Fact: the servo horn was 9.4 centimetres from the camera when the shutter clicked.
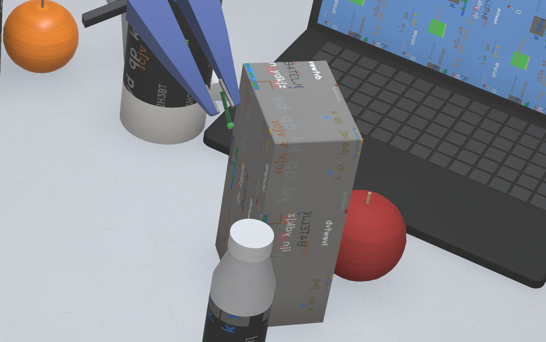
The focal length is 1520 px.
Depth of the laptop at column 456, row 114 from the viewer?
About 138.8 centimetres.
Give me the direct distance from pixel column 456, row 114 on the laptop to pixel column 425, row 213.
About 15.1 centimetres.
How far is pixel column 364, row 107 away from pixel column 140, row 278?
About 30.4 centimetres.
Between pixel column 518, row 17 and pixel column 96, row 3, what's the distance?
About 40.6 centimetres.
